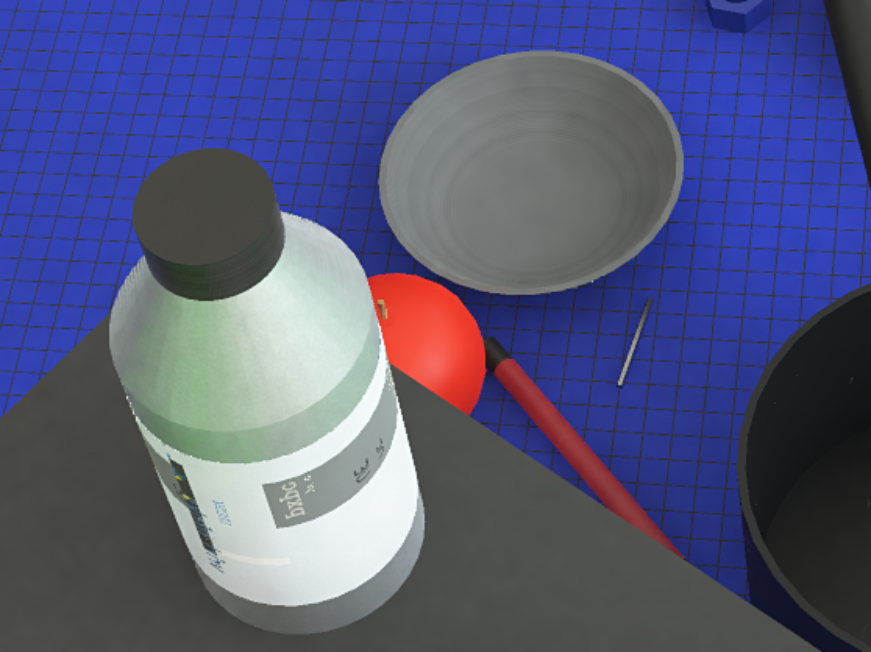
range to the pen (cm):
103.4
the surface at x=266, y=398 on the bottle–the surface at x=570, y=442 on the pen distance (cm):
48.6
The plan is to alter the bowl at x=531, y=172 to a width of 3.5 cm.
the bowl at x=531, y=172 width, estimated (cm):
12.6
